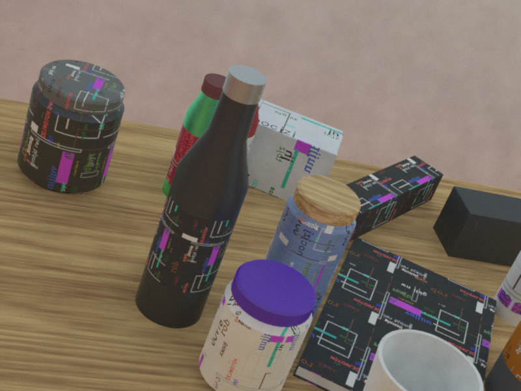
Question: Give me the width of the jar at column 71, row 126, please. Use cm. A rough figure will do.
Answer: 9cm.

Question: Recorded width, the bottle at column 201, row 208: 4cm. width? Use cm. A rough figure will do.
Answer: 4cm.

